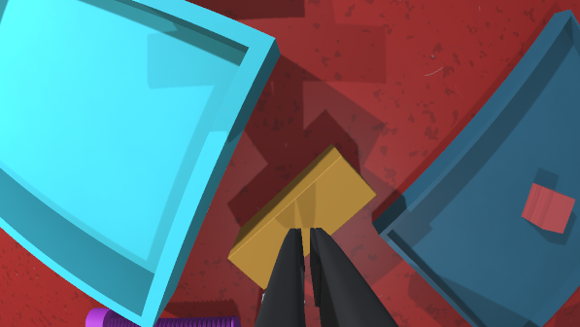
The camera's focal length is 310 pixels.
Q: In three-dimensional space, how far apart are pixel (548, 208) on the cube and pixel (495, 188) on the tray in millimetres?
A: 40 mm.
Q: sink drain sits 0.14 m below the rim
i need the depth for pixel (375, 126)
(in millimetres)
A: 167 mm.
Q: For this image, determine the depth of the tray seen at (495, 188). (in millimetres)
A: 170 mm.
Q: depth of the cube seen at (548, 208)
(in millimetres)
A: 148 mm.
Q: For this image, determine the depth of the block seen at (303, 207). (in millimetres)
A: 137 mm.
